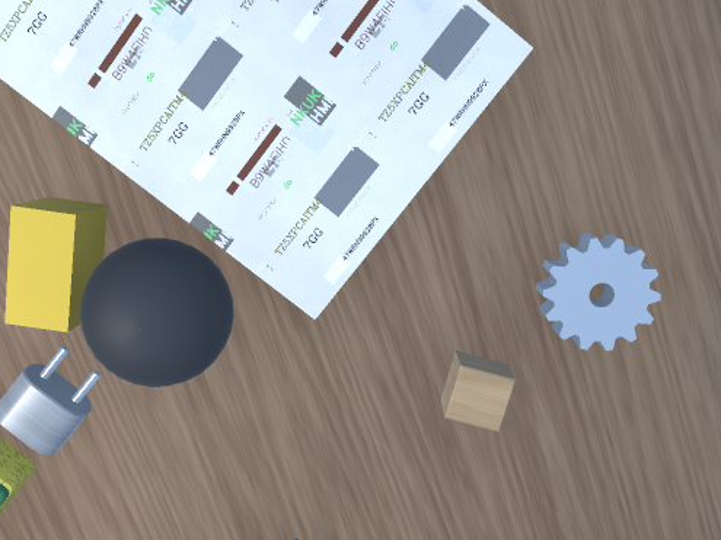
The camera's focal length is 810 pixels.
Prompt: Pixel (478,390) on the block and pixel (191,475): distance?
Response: I get 154 mm.

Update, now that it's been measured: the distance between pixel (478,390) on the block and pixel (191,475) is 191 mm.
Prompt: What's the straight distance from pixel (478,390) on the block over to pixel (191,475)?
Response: 191 mm

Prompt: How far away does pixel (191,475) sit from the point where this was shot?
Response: 512 mm from the camera.

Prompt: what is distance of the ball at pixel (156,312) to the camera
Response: It's 410 mm away.

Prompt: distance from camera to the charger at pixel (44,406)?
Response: It's 473 mm away.

